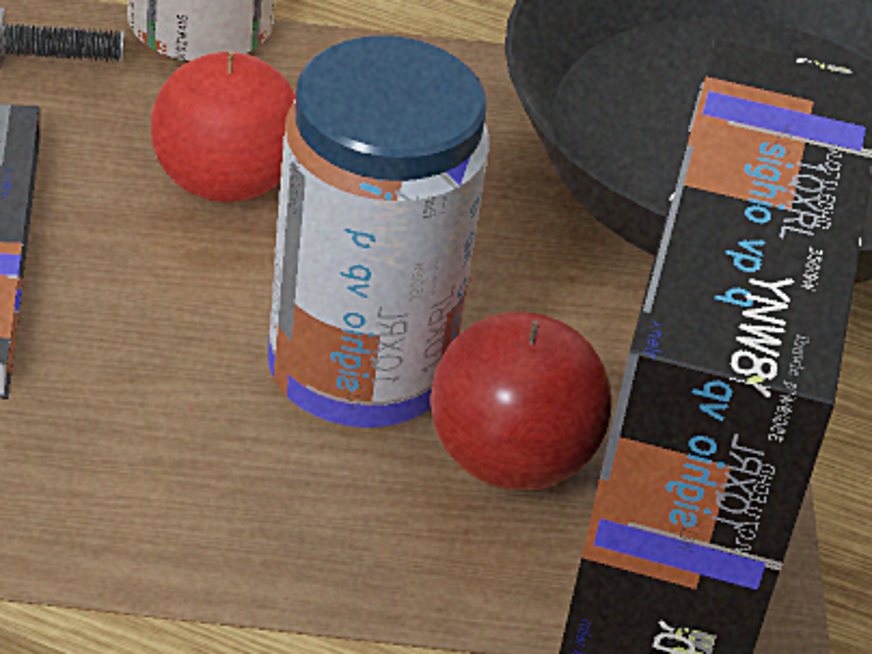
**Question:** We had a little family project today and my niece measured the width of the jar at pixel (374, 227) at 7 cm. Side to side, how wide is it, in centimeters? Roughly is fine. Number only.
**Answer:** 7

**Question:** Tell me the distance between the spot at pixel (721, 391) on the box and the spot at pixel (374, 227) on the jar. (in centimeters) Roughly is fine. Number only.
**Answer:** 19

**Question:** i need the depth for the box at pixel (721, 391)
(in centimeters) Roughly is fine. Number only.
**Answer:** 61

